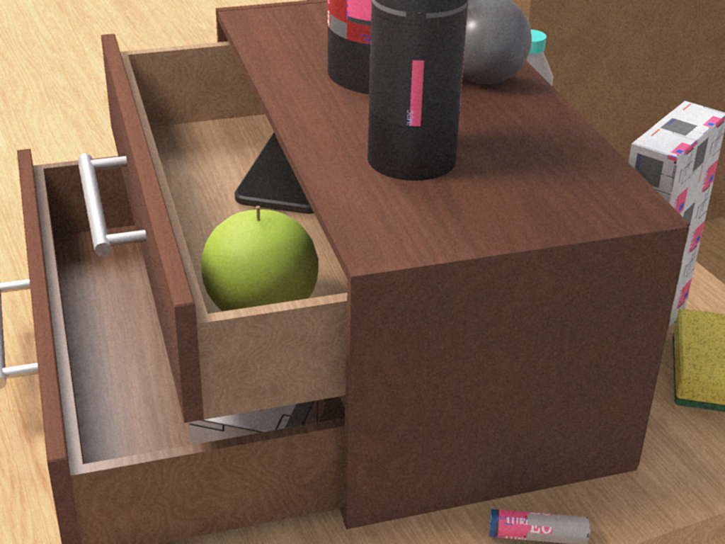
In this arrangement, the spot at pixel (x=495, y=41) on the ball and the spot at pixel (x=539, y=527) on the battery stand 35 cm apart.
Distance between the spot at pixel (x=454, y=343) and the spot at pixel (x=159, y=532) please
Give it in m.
0.231 m
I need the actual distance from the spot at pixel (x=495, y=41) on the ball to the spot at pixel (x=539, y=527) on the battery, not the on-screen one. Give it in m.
It comes to 0.35 m.
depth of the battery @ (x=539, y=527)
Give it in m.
The depth is 0.769 m.
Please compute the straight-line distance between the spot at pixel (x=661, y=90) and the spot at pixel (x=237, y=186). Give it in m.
Straight line: 1.472 m.
